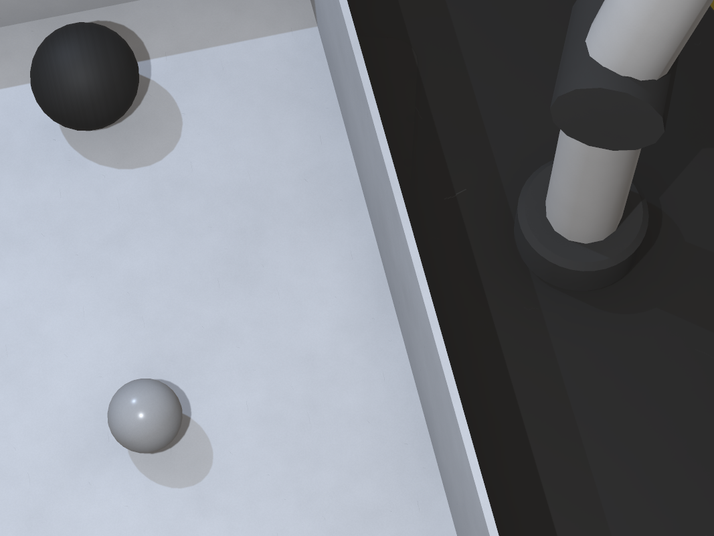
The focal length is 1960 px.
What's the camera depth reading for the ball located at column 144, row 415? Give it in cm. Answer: 110.3
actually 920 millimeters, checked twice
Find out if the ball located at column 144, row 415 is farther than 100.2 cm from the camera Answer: Nope
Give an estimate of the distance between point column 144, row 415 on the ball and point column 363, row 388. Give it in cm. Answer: 11.2
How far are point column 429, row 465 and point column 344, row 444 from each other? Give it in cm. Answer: 4.2
